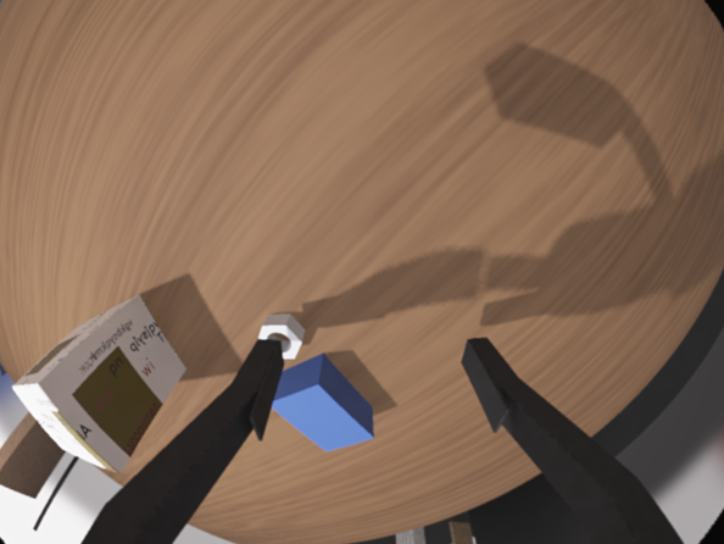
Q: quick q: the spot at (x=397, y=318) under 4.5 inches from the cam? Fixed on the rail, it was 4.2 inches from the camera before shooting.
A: yes
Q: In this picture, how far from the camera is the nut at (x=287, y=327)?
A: The nut at (x=287, y=327) has a depth from the camera of 3.8 inches.
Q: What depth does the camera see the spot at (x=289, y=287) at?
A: The spot at (x=289, y=287) sits 4 inches from the camera.
